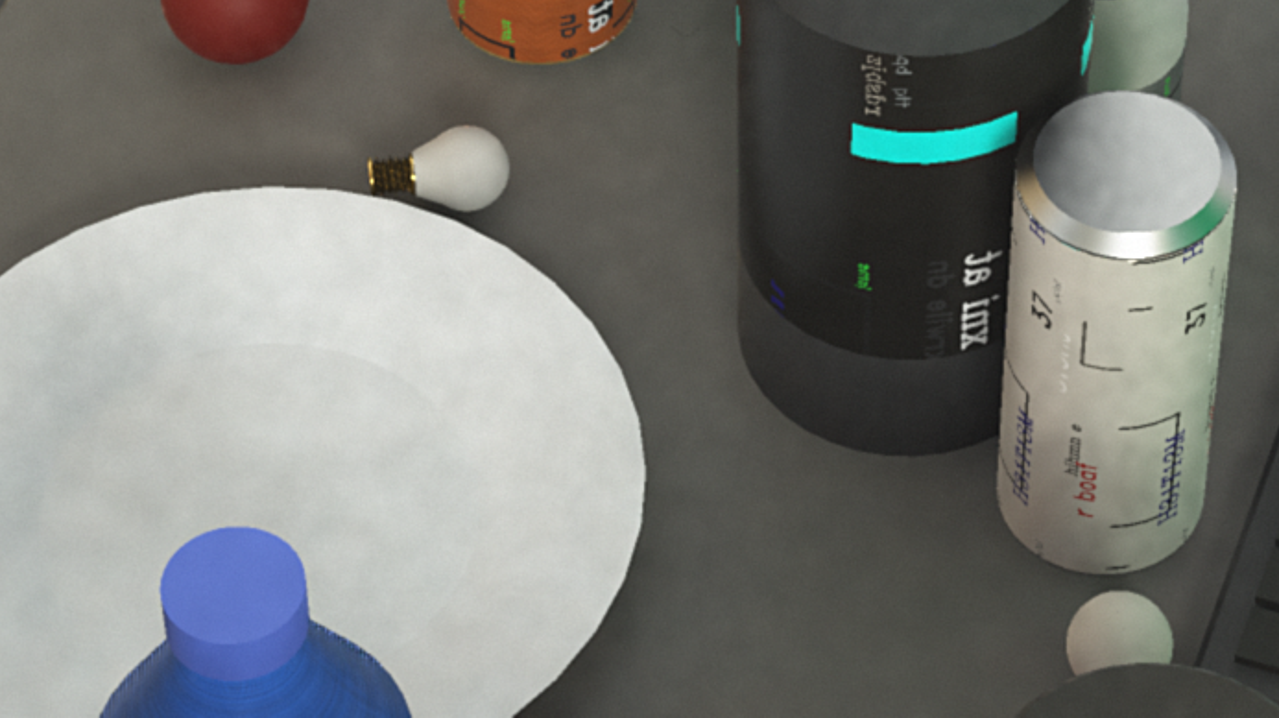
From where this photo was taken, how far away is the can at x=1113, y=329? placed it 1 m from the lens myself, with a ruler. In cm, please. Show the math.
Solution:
Depth ~ 100.0 cm (as stated)
There's nothing to calculate: the depth is 100.0 cm.
